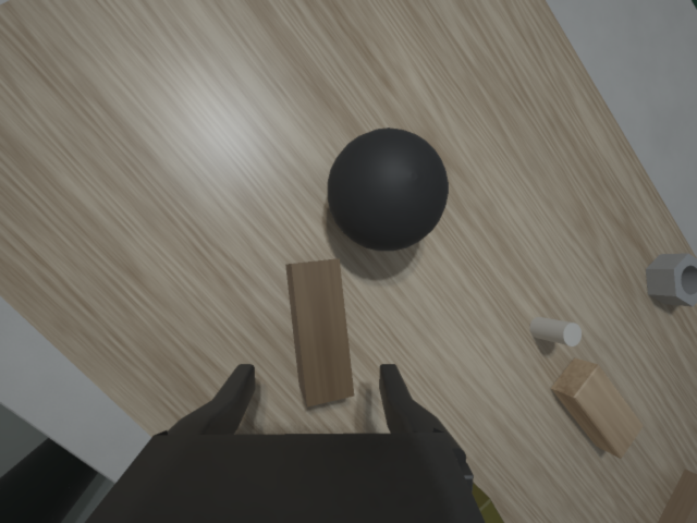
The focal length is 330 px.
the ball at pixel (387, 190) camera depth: 154 millimetres
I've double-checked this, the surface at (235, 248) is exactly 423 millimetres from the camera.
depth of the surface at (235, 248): 423 millimetres
